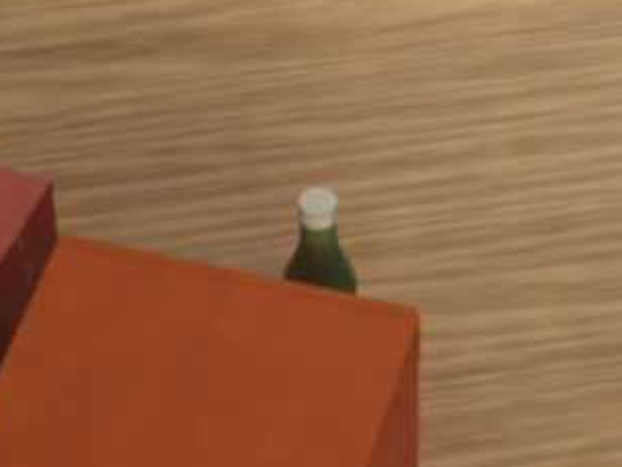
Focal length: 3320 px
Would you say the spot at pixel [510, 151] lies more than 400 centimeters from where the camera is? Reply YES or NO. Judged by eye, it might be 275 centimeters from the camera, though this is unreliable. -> NO
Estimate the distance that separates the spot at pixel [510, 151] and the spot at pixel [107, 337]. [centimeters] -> 57 centimeters
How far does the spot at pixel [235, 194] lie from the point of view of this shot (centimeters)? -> 296 centimeters
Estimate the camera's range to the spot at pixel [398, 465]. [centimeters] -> 261 centimeters
